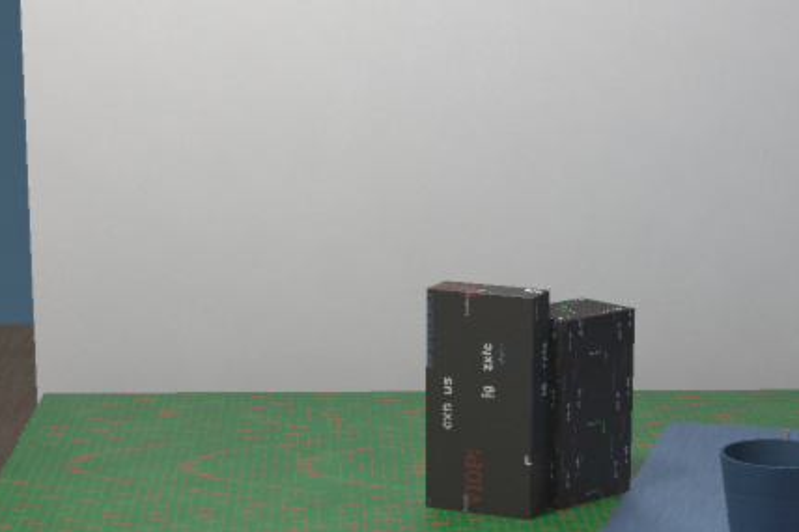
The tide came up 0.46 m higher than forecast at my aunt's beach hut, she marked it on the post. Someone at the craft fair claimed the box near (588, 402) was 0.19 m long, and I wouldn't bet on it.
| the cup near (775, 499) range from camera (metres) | 1.67 |
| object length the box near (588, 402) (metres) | 0.17 |
